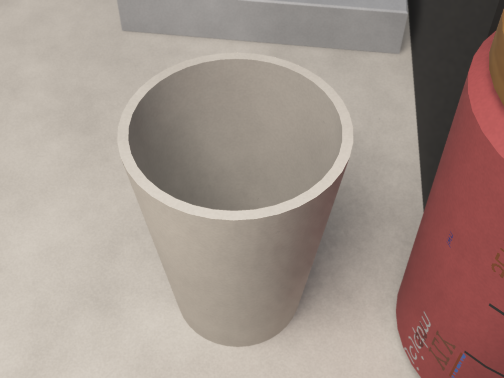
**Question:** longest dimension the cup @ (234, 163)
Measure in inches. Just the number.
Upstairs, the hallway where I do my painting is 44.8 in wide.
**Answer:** 3.5

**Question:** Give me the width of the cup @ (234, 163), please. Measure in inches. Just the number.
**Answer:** 2.4

